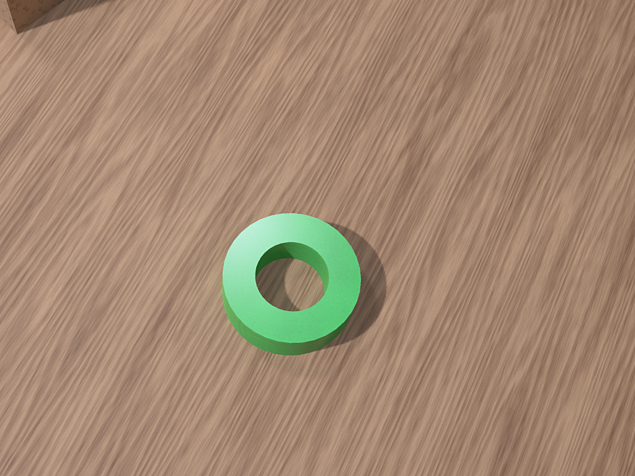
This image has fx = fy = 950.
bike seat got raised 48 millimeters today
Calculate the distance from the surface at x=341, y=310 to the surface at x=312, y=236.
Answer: 36 millimeters.
